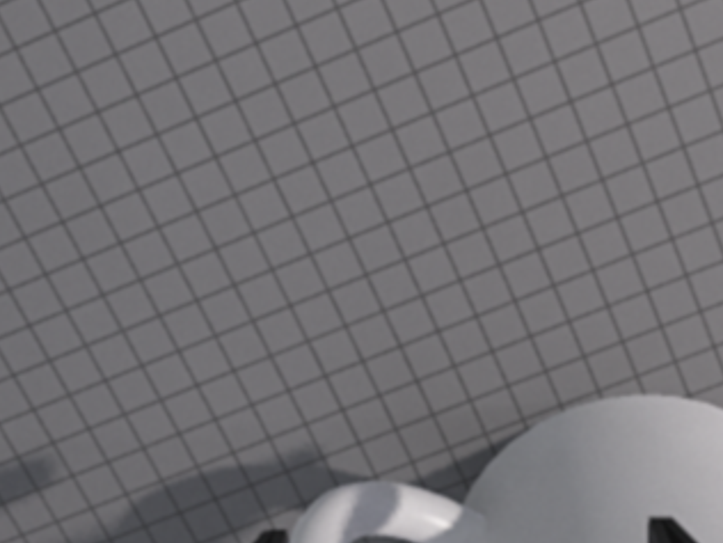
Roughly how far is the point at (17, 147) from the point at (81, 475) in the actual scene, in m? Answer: 0.074
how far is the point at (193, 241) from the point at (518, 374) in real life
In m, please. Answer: 0.074
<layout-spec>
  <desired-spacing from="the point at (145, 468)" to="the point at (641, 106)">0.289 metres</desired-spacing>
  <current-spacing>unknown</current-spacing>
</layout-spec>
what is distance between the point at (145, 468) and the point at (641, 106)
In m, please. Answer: 0.132
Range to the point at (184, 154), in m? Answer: 0.205
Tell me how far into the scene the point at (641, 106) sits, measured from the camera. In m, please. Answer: 0.193
